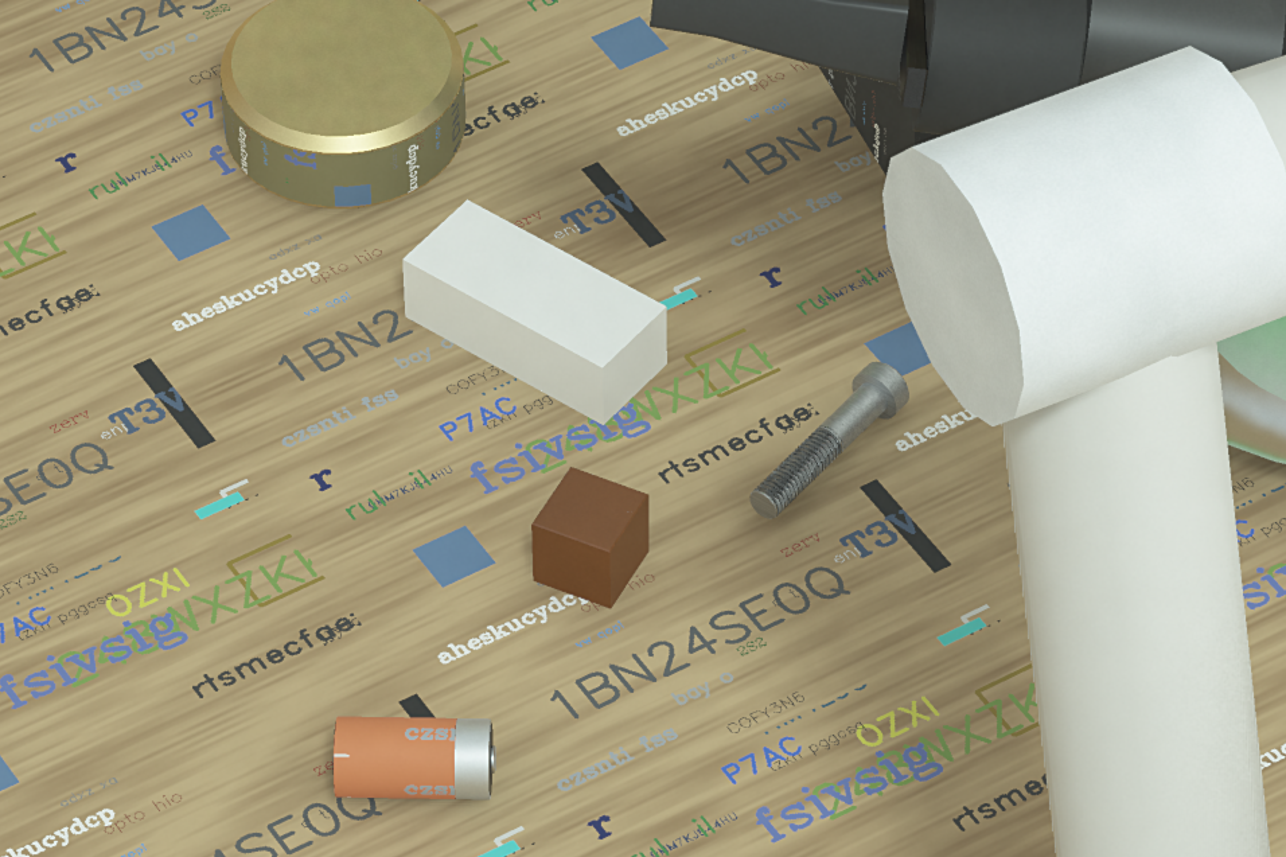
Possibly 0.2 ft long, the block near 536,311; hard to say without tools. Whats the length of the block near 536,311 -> 0.3 ft
